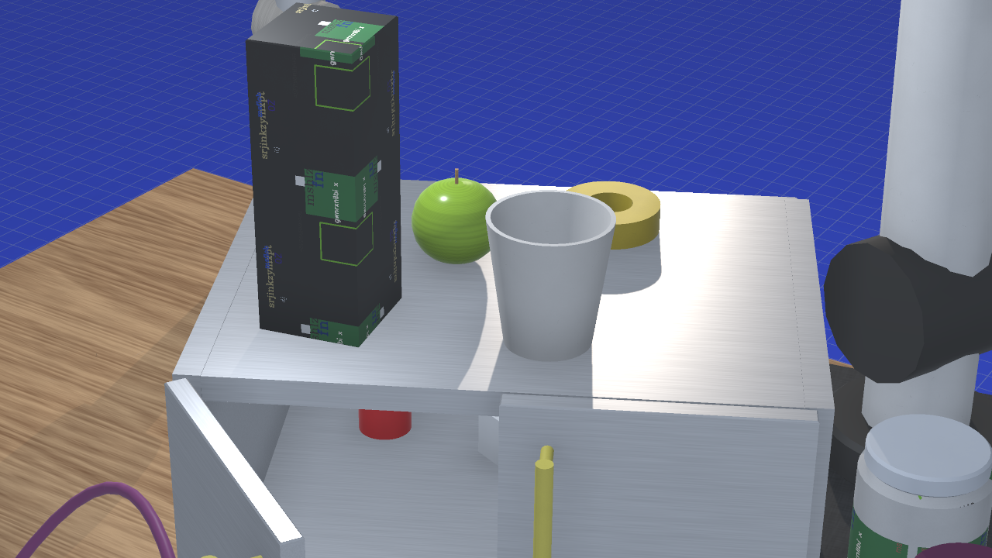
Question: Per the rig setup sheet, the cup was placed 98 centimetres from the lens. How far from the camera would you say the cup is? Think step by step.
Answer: Depth: about 98.0 cm (your figure)
There's nothing to calculate: the depth is 98.0 cm.
